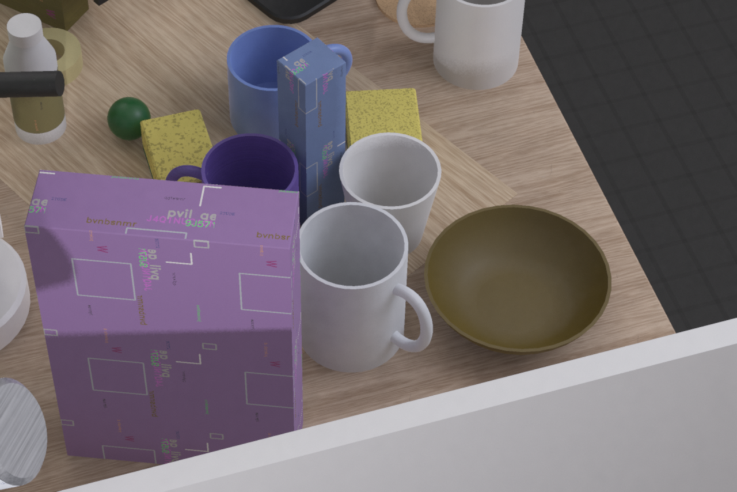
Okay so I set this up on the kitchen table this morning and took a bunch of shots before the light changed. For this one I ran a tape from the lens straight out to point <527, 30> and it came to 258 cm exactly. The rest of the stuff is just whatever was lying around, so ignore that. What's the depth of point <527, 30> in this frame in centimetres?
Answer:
258 cm.
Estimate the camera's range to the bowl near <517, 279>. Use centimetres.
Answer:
141 cm.
